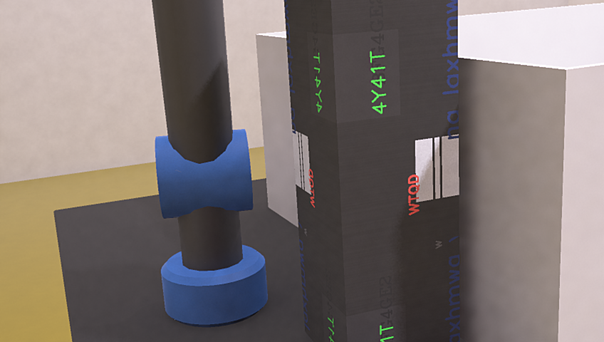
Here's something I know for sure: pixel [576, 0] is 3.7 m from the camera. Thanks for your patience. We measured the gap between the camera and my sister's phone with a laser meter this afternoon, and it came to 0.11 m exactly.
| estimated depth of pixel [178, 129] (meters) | 0.358 |
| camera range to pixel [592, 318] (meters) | 0.294 |
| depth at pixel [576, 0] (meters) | 3.7 |
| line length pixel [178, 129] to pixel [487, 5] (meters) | 3.458 |
